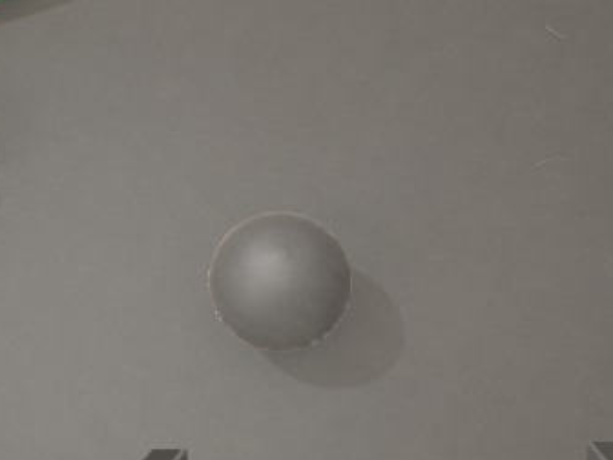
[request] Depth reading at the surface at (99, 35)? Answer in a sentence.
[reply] Along the camera's viewing axis, the surface at (99, 35) is 22.8 centimetres out.
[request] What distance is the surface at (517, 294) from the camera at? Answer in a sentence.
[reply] The scene depth at the surface at (517, 294) is 18.4 centimetres.
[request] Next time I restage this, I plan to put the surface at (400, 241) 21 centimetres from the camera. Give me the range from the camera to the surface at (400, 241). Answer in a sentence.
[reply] In camera coordinates, the surface at (400, 241) has a depth of 19.2 centimetres.
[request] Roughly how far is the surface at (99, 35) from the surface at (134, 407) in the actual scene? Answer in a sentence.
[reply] Going straight from the surface at (99, 35) to the surface at (134, 407) covers 14.7 centimetres.
